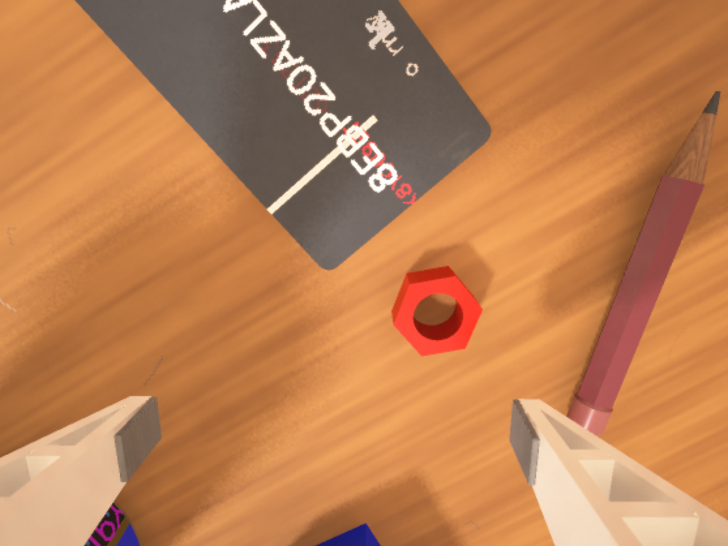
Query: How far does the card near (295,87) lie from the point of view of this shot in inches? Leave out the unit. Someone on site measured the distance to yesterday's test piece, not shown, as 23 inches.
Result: 4
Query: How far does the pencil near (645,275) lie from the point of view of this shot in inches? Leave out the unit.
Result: 5
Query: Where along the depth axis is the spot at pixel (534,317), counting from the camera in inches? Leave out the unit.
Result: 5
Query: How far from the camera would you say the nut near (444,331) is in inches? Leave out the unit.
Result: 5
